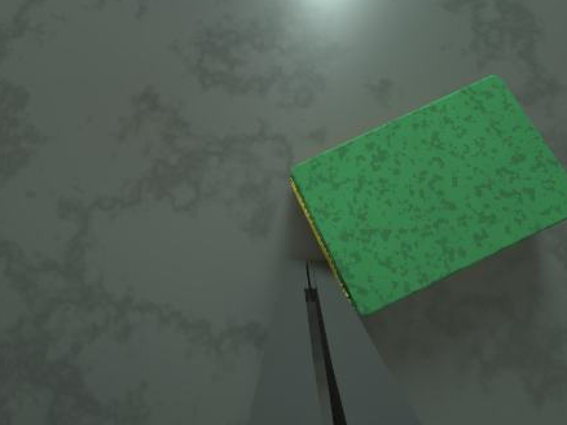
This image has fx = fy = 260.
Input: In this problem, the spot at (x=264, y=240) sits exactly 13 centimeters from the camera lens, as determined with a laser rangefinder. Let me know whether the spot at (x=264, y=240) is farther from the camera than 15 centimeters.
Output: No
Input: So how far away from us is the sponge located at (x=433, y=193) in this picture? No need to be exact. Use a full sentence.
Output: The sponge located at (x=433, y=193) has a depth from the camera of 11 centimeters.
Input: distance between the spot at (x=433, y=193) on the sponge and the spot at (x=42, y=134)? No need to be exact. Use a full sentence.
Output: A straight line from the spot at (x=433, y=193) on the sponge to the spot at (x=42, y=134) would be 20 centimeters long.
